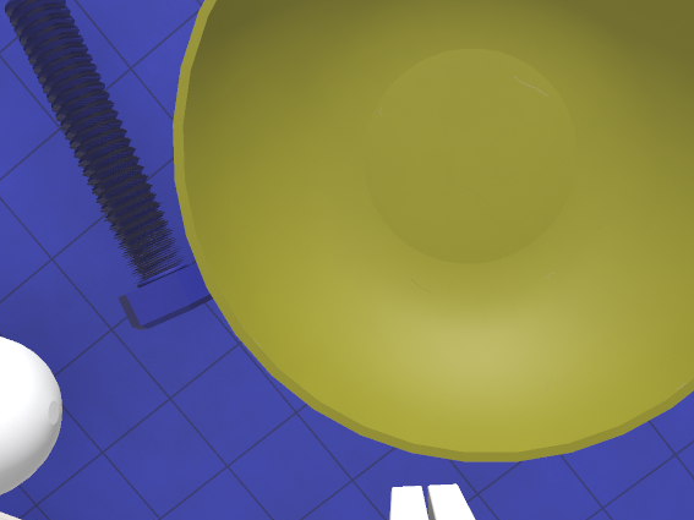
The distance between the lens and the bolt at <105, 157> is 228 millimetres.
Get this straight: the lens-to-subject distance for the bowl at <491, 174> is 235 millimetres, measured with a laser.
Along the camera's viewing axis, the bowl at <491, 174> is 235 millimetres out.
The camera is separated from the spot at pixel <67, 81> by 217 millimetres.
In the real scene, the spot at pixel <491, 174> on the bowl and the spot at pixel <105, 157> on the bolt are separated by 128 millimetres, point to point.
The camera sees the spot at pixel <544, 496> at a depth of 250 millimetres.
